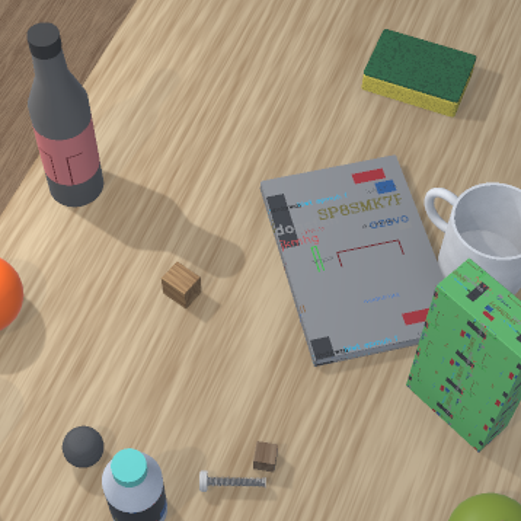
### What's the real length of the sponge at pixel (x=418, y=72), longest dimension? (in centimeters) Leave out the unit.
11.3

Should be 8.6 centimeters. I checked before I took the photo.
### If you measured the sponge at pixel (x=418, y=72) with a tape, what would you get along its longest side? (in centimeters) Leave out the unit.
8.6

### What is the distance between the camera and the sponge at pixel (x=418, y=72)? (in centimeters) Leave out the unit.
92.8

